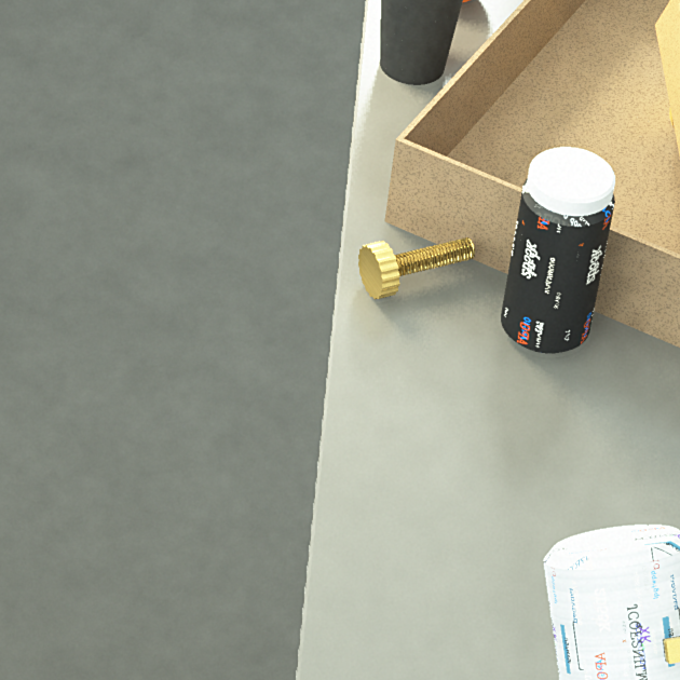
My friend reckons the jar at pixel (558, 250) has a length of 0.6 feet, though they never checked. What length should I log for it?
The overall length of the jar at pixel (558, 250) works out to 0.5 feet.
